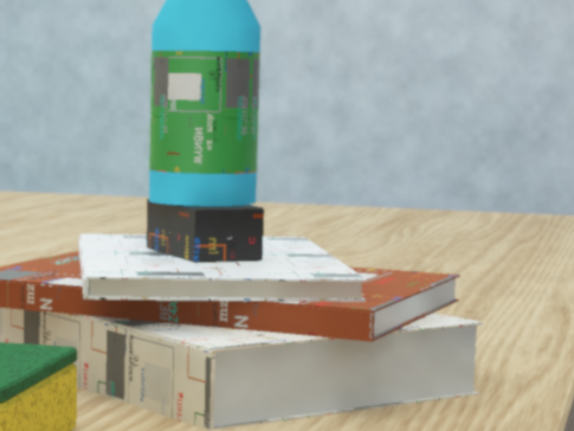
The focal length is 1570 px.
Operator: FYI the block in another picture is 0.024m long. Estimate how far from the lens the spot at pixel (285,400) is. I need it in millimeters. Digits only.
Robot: 664
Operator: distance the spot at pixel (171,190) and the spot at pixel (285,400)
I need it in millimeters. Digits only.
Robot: 133
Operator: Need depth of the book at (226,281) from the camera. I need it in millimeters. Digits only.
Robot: 682
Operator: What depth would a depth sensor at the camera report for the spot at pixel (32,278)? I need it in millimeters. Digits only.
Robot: 734
